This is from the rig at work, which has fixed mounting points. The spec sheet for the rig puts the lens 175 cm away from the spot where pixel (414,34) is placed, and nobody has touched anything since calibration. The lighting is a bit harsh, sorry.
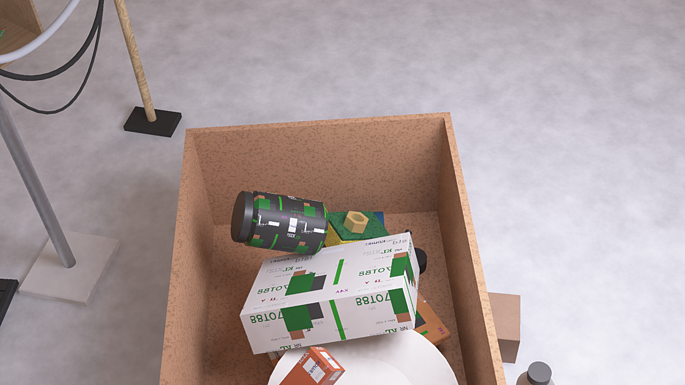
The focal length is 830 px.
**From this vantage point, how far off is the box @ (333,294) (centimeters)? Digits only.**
107.3

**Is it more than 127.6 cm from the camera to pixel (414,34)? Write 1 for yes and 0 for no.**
1

